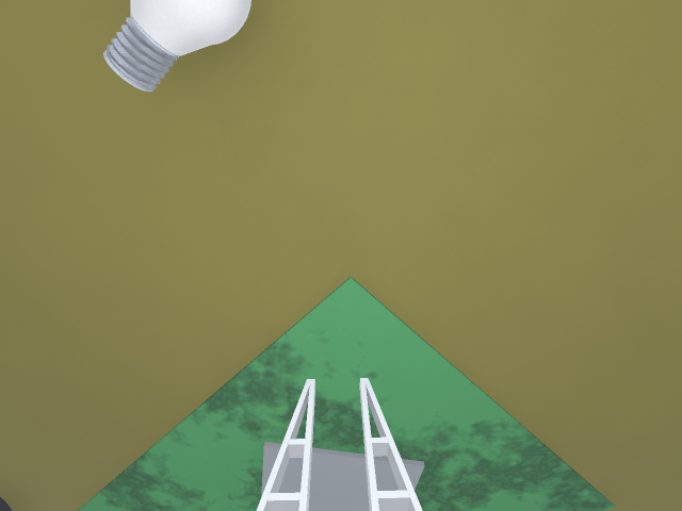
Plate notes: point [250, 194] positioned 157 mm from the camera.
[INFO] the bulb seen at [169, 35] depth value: 107 mm
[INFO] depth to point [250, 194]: 157 mm
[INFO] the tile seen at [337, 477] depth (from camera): 248 mm
